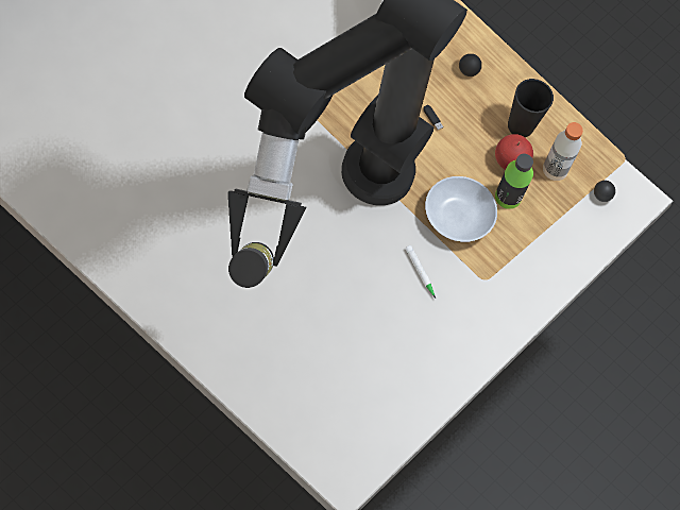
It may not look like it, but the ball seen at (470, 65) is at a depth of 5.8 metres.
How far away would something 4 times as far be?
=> 23.2 metres
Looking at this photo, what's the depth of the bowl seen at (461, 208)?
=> 5.69 metres
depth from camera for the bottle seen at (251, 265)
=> 5 metres
